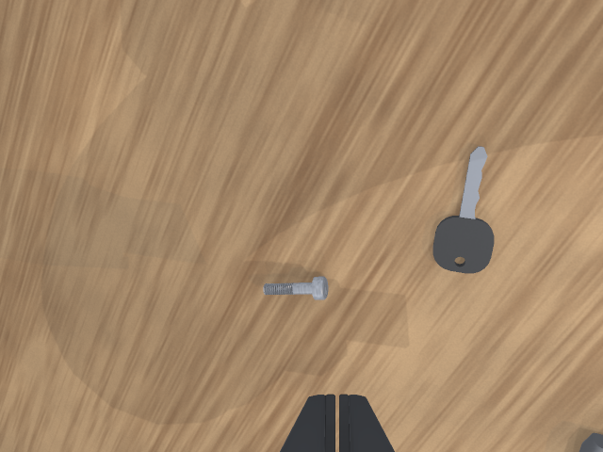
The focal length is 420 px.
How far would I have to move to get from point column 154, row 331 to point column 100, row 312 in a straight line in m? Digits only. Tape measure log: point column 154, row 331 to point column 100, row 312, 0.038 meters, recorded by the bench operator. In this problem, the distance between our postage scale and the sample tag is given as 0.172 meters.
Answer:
0.038
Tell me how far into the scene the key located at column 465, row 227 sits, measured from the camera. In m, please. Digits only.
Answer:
0.188
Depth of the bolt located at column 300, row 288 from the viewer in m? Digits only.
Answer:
0.217
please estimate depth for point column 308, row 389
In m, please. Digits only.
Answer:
0.242
